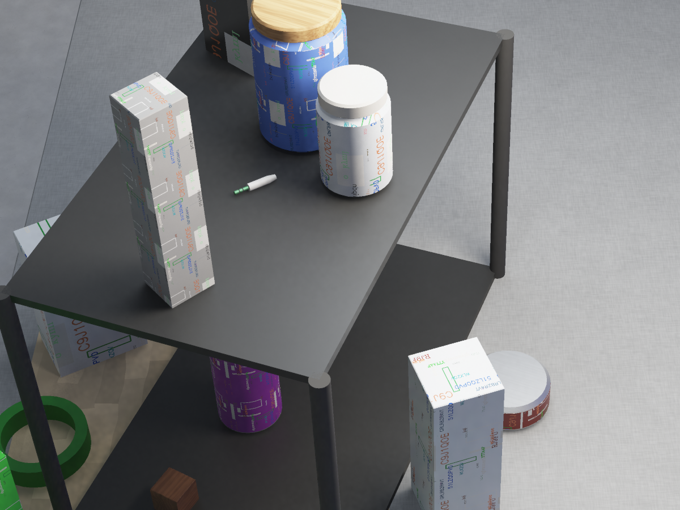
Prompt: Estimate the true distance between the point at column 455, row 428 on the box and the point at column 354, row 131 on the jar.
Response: It comes to 28.7 cm.

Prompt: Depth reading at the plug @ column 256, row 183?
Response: I'd say 134.5 cm.

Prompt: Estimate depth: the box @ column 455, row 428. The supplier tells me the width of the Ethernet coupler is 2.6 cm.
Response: Roughly 136.4 cm from the viewpoint.

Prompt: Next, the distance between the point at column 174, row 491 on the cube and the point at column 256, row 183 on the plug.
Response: It's about 32.9 cm.

